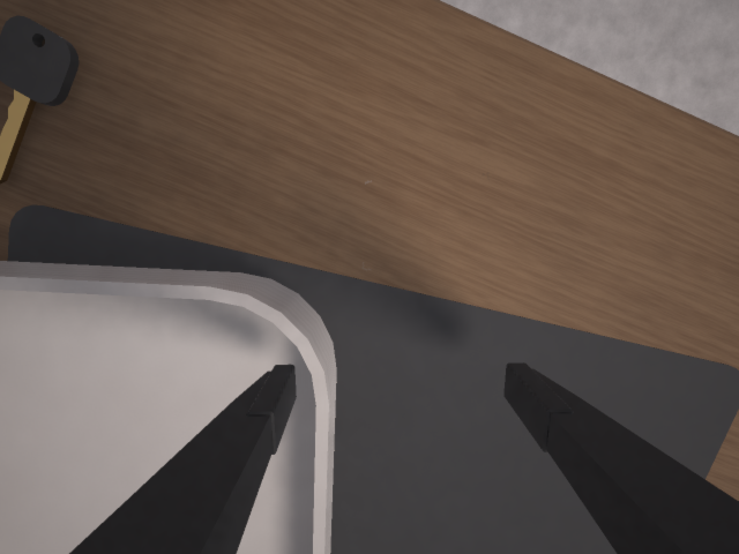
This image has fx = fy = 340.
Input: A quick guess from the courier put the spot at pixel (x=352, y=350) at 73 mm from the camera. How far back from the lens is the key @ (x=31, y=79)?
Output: 111 mm or so.
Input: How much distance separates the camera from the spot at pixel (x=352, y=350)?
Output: Approximately 130 mm.
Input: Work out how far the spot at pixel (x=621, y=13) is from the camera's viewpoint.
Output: The spot at pixel (x=621, y=13) sits about 920 mm away.
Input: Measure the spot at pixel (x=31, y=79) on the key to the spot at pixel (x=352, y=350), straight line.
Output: About 139 mm, straight-line.
